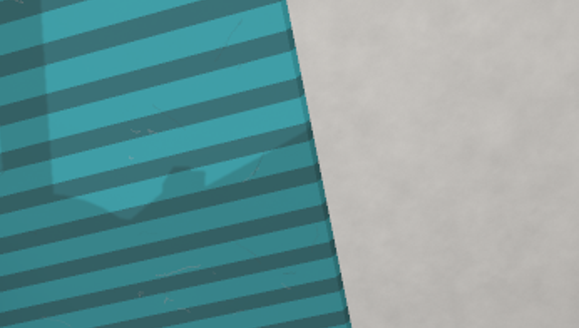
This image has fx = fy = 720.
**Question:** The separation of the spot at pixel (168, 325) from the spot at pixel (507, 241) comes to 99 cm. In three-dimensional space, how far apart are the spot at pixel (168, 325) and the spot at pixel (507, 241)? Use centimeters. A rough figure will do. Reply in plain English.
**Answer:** 99 cm

